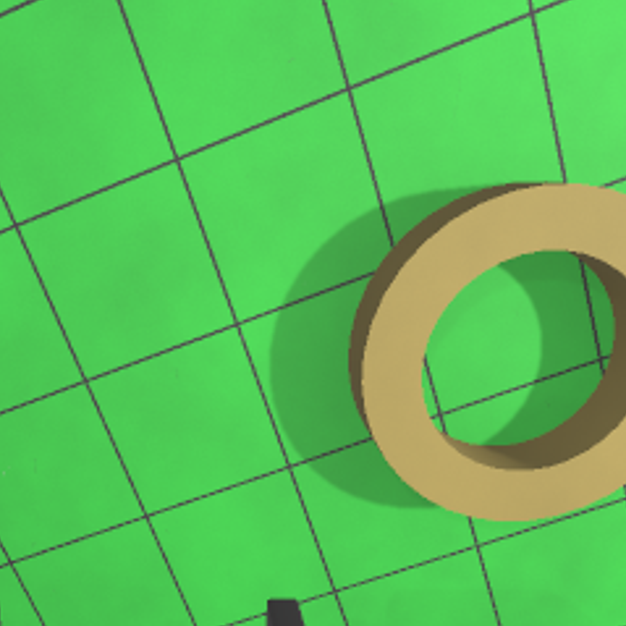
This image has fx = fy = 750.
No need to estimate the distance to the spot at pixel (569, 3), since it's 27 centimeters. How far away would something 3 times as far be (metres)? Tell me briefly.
It works out to 0.81 meters.
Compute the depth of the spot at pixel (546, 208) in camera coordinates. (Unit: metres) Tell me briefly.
Depth: 0.256 meters.
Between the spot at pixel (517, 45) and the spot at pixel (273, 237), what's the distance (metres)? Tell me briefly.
Straight line: 0.096 meters.
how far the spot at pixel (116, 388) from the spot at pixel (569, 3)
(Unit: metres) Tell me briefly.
I get 0.193 meters.
